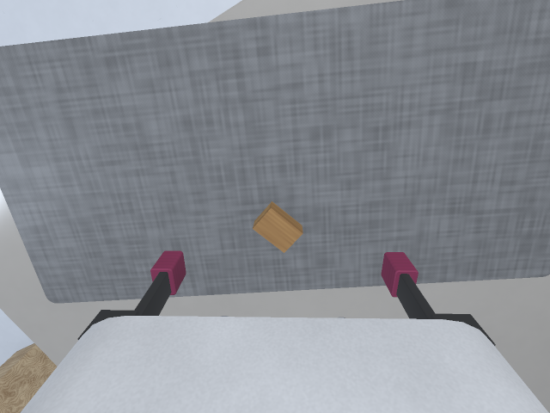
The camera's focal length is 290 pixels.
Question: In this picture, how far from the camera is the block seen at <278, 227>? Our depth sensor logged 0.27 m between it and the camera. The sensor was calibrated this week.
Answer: 0.27 m.

